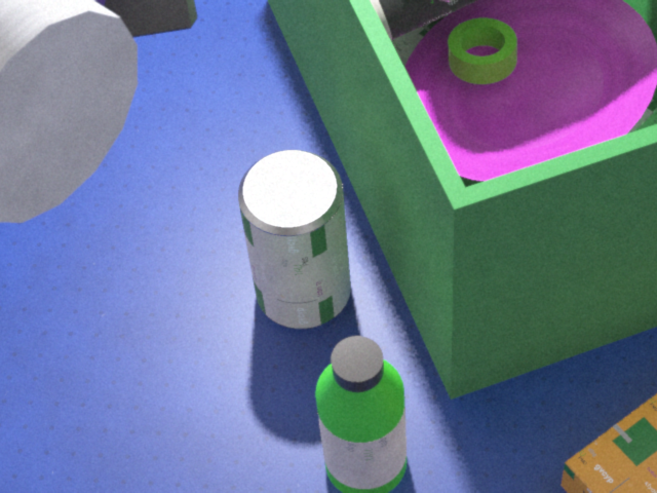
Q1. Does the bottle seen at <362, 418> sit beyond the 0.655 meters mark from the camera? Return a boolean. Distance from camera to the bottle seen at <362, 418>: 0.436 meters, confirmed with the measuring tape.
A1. false

